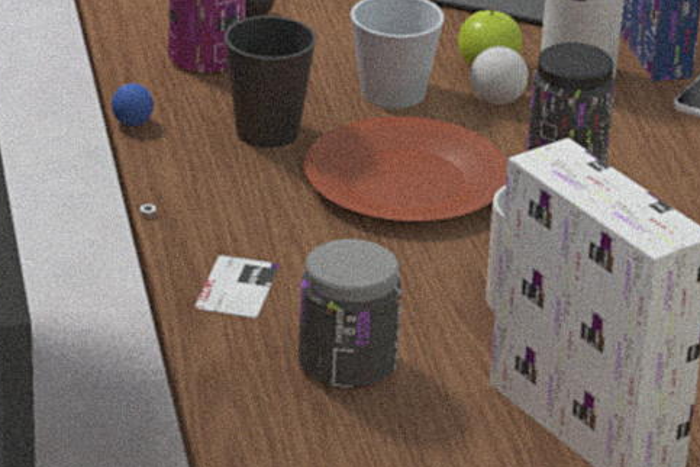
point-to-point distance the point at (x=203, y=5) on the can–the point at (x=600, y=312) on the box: 0.69 m.
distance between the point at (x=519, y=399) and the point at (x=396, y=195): 0.33 m.
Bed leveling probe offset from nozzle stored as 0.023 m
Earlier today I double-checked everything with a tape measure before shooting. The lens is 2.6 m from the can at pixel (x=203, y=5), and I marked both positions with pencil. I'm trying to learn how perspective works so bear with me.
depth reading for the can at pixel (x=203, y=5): 2.6 m.
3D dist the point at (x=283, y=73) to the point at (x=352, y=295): 0.38 m.
